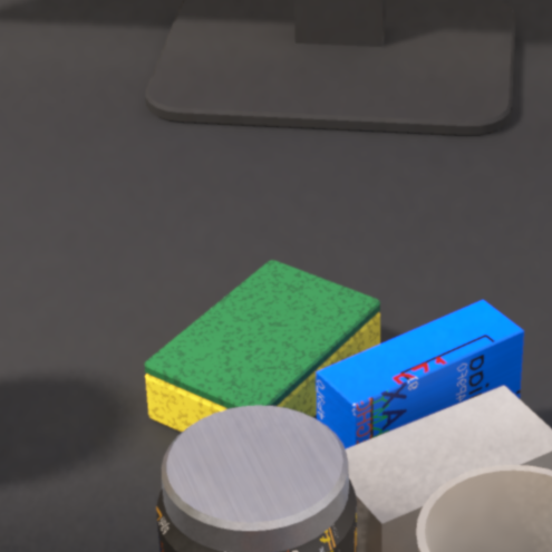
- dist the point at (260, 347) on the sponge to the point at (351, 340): 4.5 cm
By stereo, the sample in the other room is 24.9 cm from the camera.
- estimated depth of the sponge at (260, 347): 78.9 cm
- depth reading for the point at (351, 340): 80.3 cm
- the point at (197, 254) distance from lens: 91 cm
